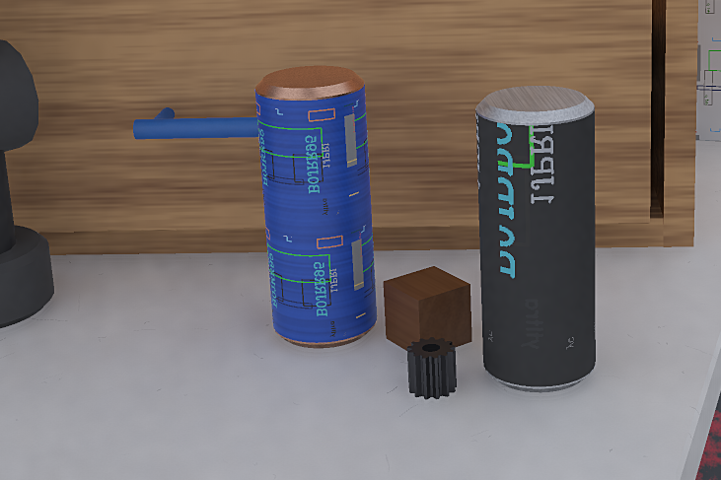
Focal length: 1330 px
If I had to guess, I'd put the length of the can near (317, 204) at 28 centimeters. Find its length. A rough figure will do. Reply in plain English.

The span of the can near (317, 204) along its longest direction is 14 centimeters.

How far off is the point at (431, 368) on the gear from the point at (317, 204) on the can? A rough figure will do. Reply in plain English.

The segment joining the point at (317, 204) on the can and the point at (431, 368) on the gear has a length of 10 centimeters.

